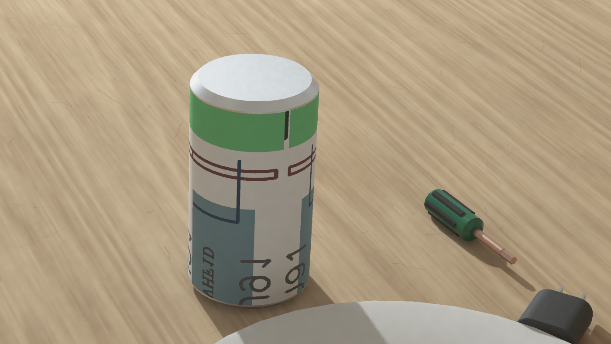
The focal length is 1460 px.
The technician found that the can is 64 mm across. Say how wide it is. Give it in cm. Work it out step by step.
Real size = 6.4 cm, as given
So the width is 6.4 cm.
